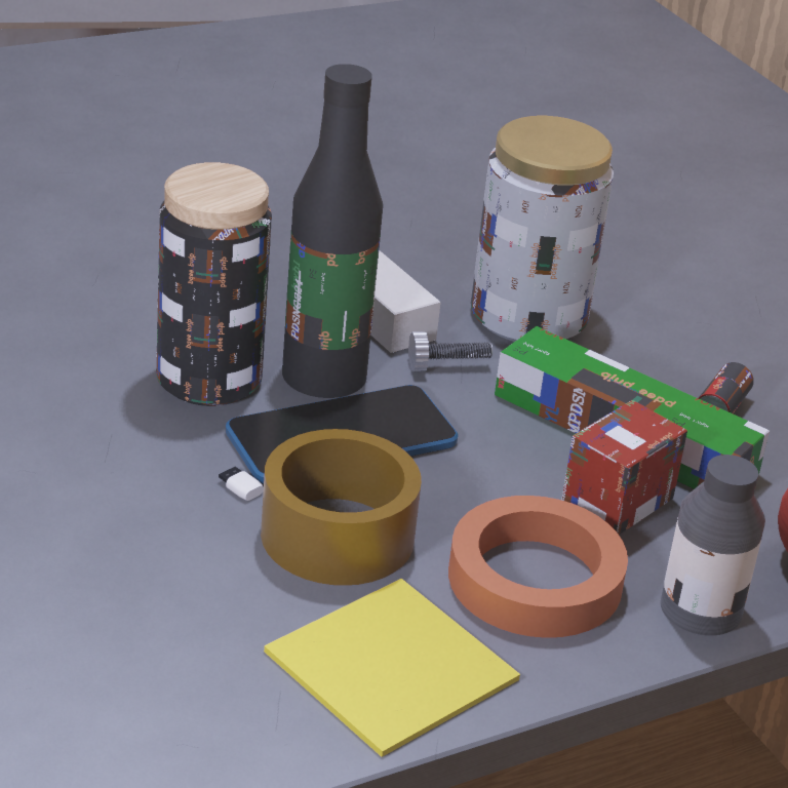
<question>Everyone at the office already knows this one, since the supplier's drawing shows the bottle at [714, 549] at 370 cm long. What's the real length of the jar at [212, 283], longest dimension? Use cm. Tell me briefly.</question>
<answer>Around 16.3 cm long.</answer>
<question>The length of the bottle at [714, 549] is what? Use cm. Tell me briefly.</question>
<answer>Roughly 11.4 cm. The 370 cm figure must have the wrong number or unit.</answer>
